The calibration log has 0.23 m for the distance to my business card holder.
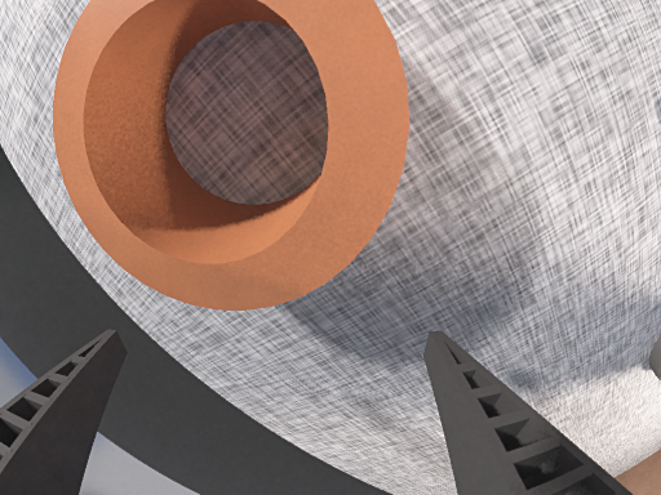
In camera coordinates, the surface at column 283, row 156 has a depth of 0.117 m.
